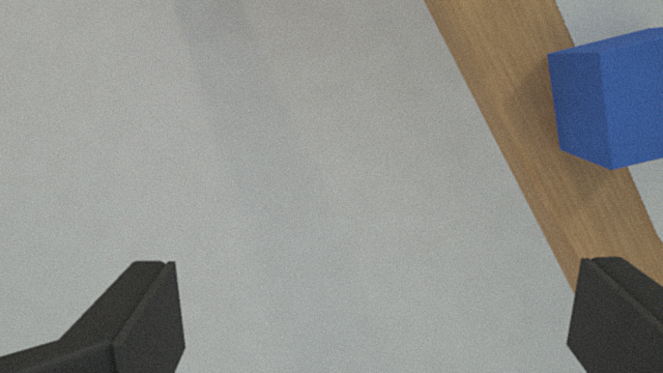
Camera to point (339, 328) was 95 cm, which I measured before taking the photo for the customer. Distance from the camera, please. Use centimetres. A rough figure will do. 95 cm
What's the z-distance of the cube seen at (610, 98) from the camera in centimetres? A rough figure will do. approx. 14 cm
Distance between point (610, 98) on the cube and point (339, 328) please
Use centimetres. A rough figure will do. approx. 87 cm
